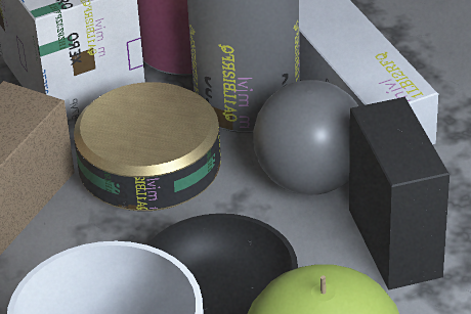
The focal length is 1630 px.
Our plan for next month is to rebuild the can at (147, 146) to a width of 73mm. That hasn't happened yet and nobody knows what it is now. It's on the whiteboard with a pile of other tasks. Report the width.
Approximately 83mm.
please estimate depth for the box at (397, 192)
Estimated at 849mm.
